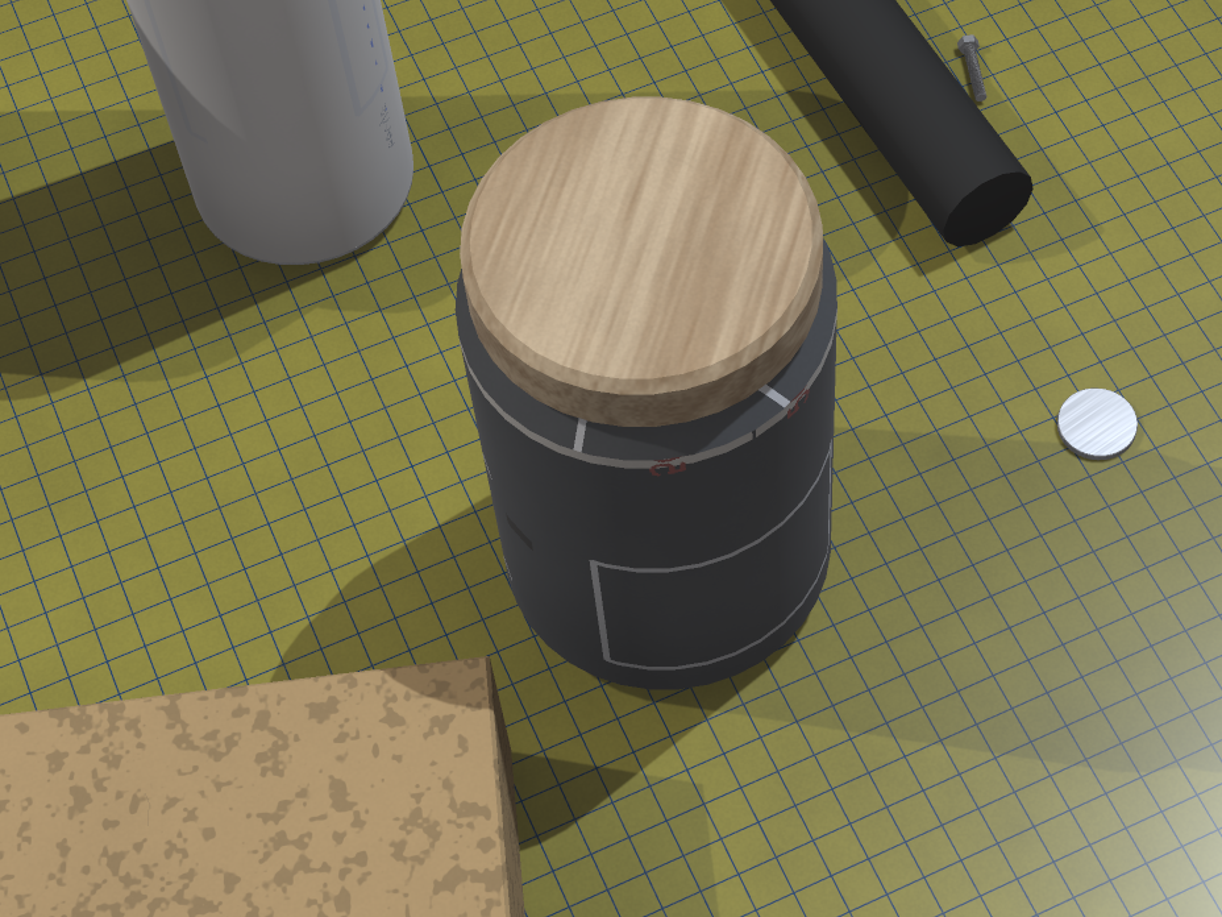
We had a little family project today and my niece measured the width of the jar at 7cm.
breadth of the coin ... 2cm.
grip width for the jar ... 7cm.
